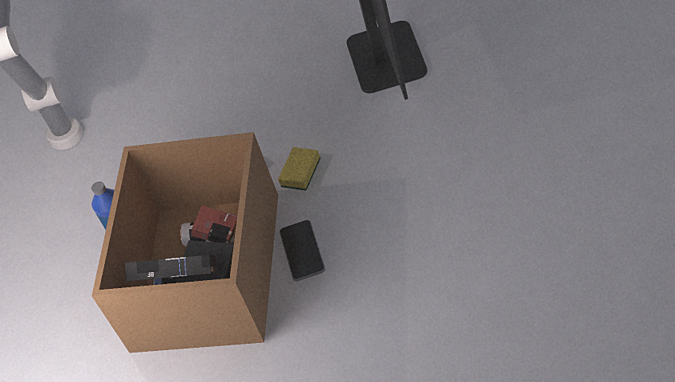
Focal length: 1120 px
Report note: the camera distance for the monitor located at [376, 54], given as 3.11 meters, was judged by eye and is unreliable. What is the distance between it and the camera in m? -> 2.77 meters
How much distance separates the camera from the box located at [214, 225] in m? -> 2.45 meters
